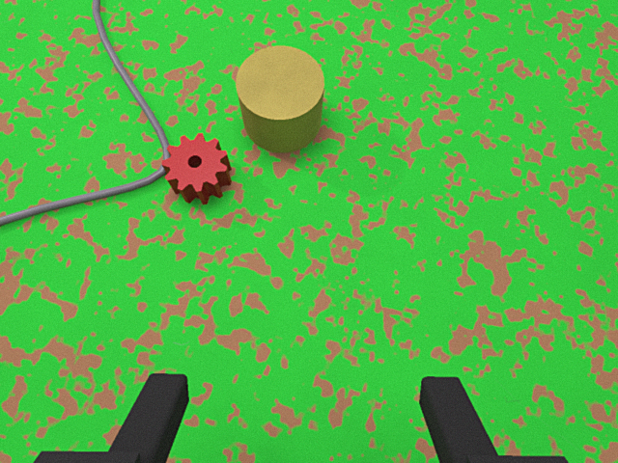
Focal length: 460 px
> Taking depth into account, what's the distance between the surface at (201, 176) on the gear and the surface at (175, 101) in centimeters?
7
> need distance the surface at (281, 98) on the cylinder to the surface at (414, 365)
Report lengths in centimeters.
16
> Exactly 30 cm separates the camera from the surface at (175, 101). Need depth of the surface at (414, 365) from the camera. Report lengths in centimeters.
25
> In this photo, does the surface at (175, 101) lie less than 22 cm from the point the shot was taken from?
no
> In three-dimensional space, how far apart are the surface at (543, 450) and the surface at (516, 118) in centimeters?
20
